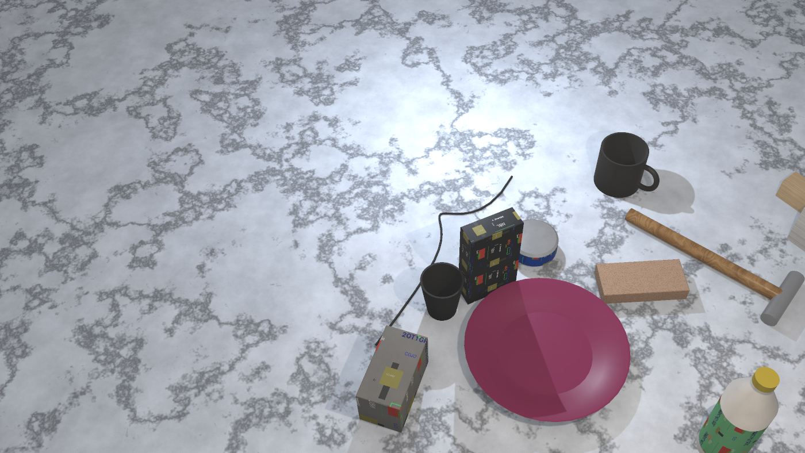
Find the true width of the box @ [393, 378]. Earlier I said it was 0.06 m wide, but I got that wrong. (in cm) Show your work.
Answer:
Distance: about 119.5 cm
Edge pixels: (367, 368), (418, 387)
Span in the image = sqrt((418 - 367)^2 + (387 - 368)^2) = 54 px
Focal length: about 790 px
Physical span = distance * span in the image / focal length = 119.5 * 54 / 790 = 8.2 cm
